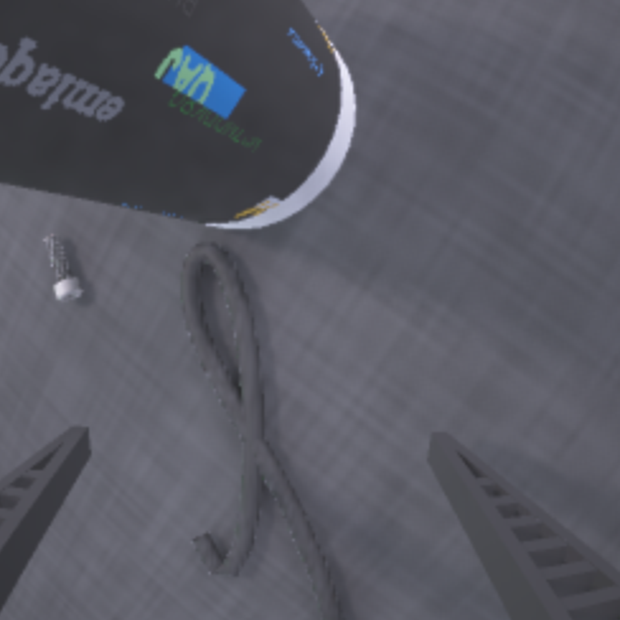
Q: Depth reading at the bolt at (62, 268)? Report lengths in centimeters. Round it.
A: 17
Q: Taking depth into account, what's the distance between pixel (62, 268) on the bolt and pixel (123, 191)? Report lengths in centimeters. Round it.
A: 9
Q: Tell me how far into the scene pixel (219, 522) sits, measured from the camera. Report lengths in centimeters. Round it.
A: 16
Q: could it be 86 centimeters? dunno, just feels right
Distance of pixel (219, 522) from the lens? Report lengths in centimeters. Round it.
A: 16
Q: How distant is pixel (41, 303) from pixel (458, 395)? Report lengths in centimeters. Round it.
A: 15
